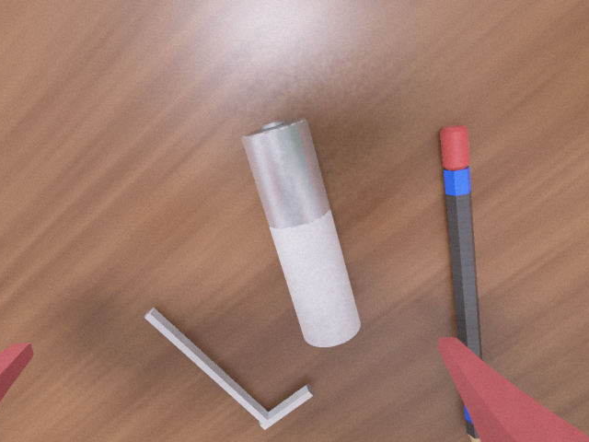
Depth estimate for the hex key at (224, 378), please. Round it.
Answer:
15cm
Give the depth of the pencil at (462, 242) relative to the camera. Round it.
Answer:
13cm
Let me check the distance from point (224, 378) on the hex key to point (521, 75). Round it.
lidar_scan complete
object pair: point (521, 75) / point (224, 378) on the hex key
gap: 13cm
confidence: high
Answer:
13cm
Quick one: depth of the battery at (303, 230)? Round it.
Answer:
11cm
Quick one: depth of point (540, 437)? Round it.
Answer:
7cm
